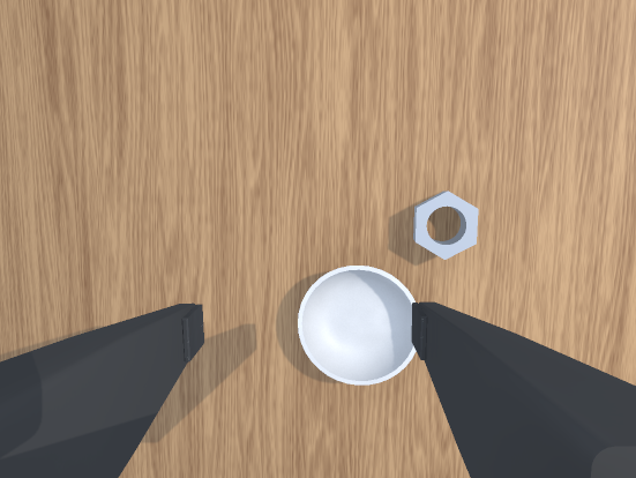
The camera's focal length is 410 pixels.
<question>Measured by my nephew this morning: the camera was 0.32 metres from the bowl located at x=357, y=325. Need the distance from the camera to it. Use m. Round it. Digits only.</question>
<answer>0.32</answer>
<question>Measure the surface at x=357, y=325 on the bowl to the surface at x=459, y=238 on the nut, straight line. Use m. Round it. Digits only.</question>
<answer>0.1</answer>
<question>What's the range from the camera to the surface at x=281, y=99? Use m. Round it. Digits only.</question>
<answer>0.31</answer>
